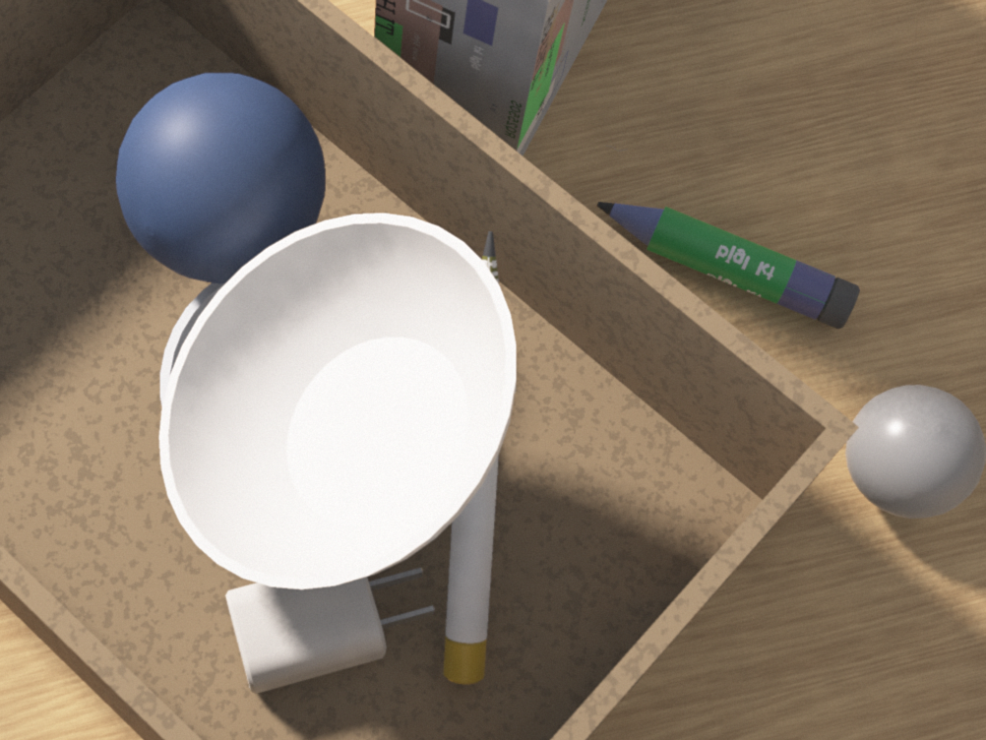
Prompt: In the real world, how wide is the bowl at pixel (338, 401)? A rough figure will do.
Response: around 5 in

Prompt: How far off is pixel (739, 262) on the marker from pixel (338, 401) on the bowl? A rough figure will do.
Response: around 6 in

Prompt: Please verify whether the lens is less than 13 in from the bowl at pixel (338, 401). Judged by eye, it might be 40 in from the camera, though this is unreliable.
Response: no

